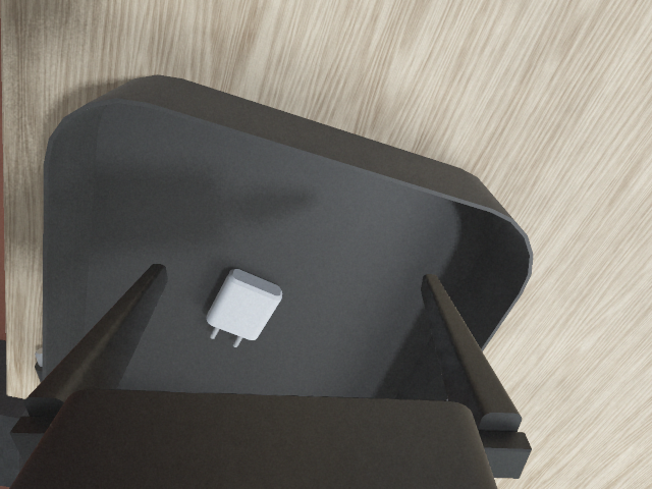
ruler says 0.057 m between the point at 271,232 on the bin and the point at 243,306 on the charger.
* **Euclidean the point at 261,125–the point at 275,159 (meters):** 0.051
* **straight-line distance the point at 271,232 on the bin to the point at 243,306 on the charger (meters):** 0.057
